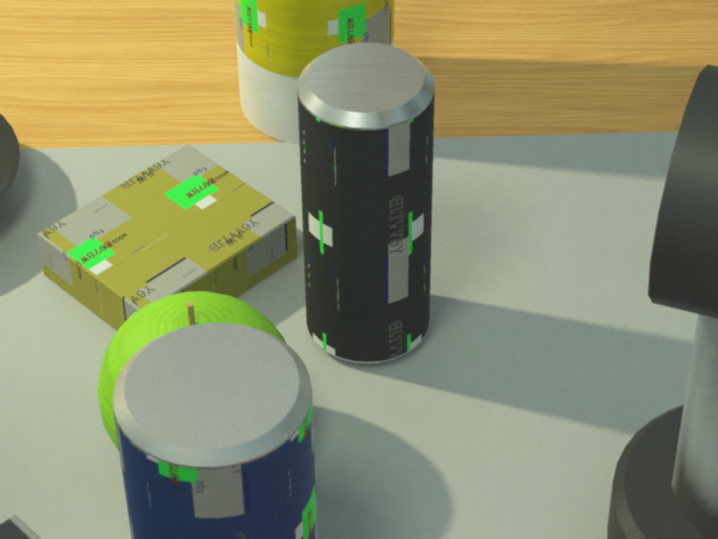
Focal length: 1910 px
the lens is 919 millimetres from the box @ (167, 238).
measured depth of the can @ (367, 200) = 822 millimetres
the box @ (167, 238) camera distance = 919 millimetres
